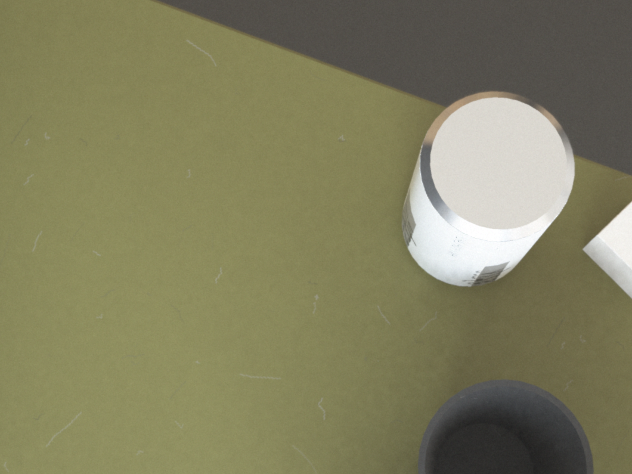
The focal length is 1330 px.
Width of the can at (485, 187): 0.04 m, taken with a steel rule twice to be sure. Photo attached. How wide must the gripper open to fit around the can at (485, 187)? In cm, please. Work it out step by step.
Actual size = 4.0 cm (as stated)
There's nothing to calculate: the width is 4.0 cm.
